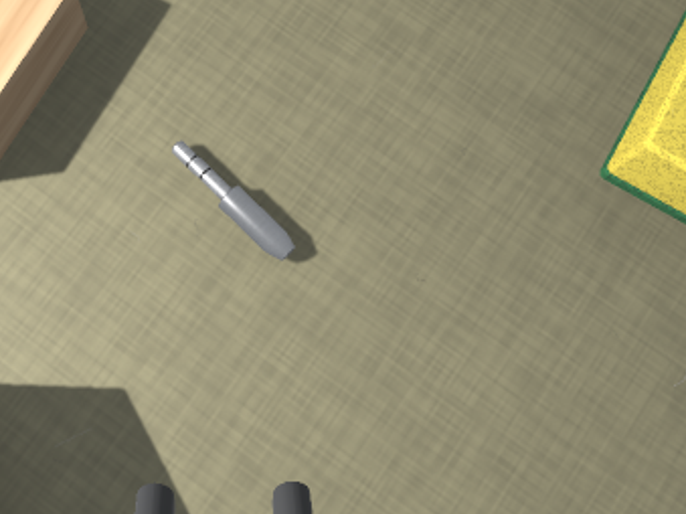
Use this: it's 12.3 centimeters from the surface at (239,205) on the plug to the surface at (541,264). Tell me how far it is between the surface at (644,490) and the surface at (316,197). 16.8 centimeters
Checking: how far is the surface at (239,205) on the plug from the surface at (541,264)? 12.3 centimeters
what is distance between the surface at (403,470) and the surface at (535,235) 10.8 centimeters
